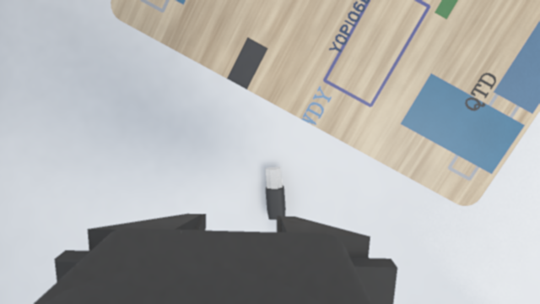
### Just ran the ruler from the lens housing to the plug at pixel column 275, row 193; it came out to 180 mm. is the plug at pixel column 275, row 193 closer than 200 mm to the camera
yes

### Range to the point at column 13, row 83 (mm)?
190 mm

